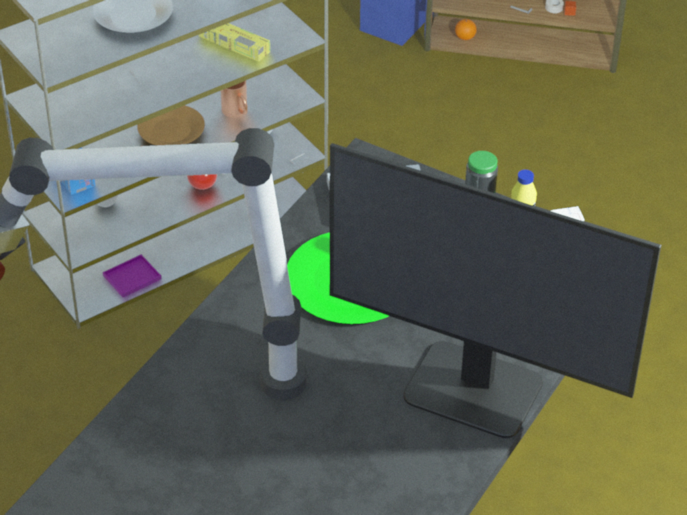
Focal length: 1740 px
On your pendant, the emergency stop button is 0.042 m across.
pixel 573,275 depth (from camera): 2.86 m.
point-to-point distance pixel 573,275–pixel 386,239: 0.34 m.
